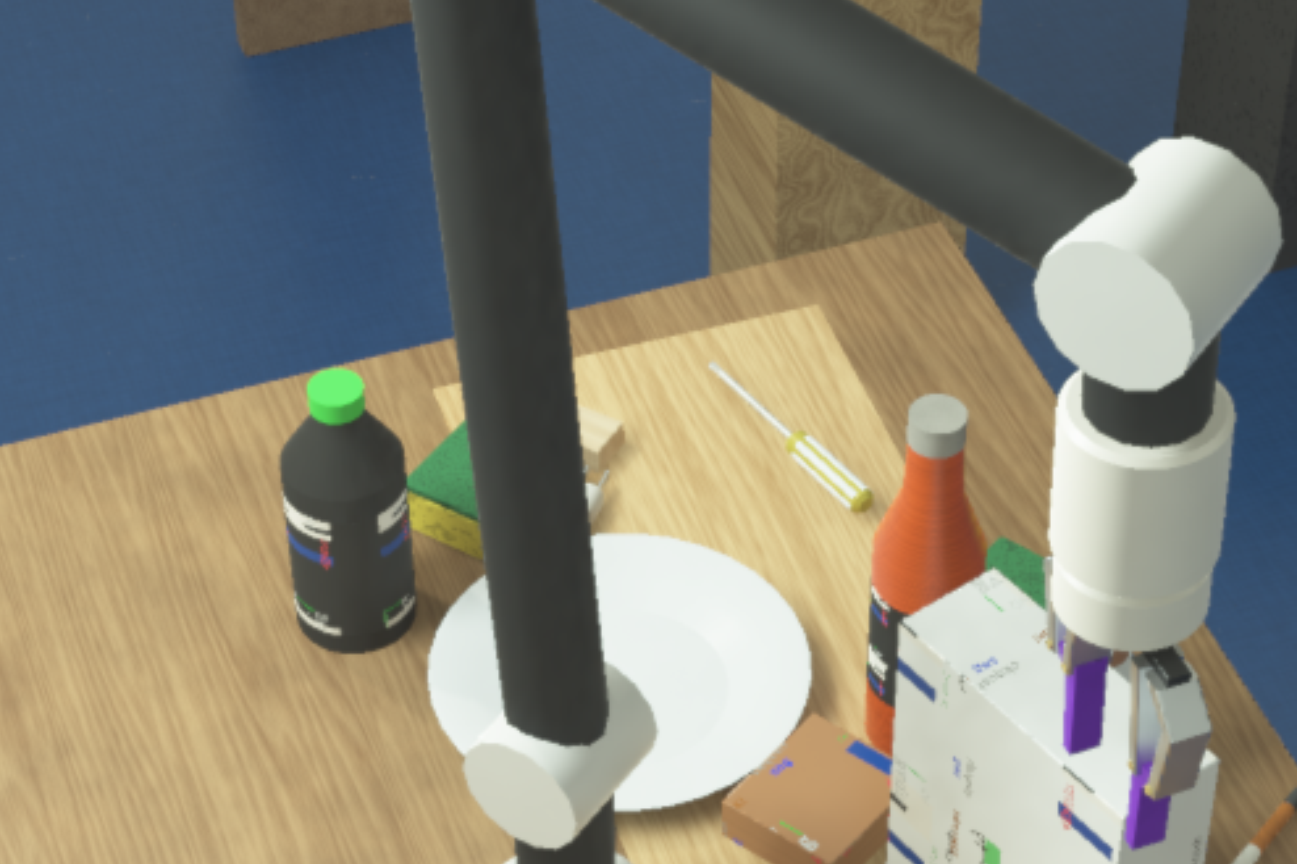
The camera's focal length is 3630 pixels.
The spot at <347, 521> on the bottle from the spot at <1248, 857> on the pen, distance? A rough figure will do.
51 centimeters

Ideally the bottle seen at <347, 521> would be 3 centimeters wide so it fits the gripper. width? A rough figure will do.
7 centimeters wide.

